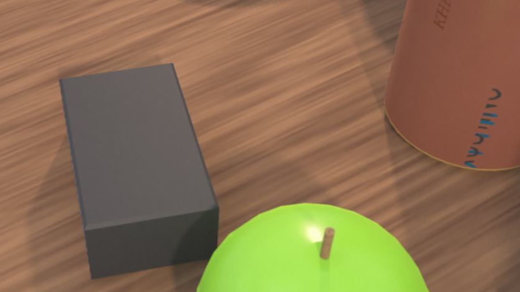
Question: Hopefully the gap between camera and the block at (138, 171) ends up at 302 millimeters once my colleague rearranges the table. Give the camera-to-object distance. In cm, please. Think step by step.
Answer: Actual size ≈ 4.3 cm
Endpoints: (74, 179), (203, 158)
Size in pixels = √((203 − 74)² + (179 − 158)²) = 131 px
Focal length ≈ 800 px
Distance = focal length × actual size ÷ size in pixels = 800 × 4.3 ÷ 131 = 26.3 cm
